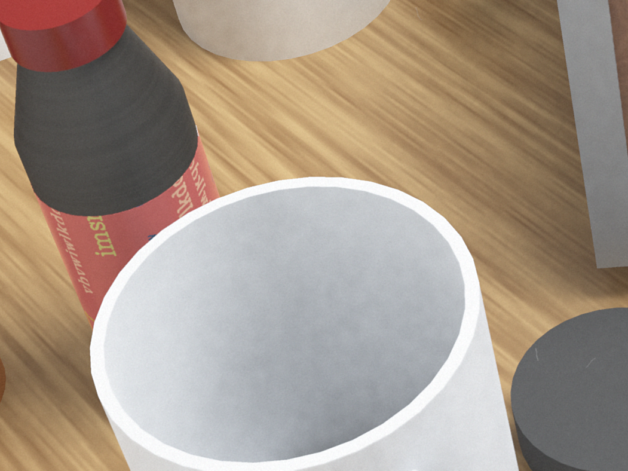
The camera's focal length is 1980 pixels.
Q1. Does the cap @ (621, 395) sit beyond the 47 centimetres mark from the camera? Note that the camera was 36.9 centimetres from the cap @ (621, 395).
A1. no

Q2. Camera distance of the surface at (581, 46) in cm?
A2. The surface at (581, 46) has a depth from the camera of 35.4 centimetres.

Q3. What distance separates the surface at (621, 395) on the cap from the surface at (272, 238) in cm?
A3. The straight-line distance between the surface at (621, 395) on the cap and the surface at (272, 238) is 7.5 centimetres.

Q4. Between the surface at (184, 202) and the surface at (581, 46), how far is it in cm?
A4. As the crow flies, the surface at (581, 46) to the surface at (184, 202) is 7.8 centimetres.

